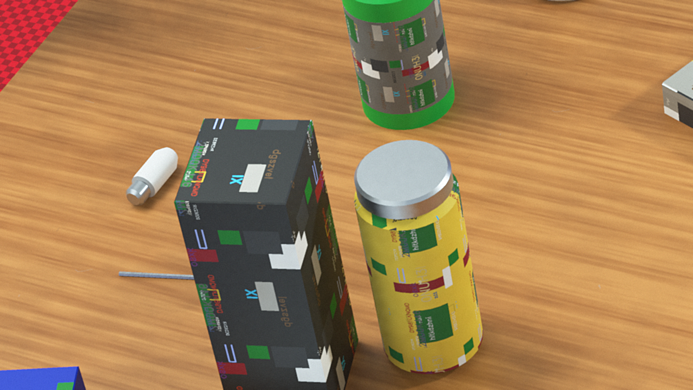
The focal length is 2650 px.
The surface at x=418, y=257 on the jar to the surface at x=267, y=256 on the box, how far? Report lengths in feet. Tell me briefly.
That's roughly 0.3 ft.

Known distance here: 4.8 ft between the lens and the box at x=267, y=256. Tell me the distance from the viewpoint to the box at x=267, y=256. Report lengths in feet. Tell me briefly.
4.8 ft.

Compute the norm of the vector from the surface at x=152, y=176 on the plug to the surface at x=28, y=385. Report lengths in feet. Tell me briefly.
I get 0.7 ft.

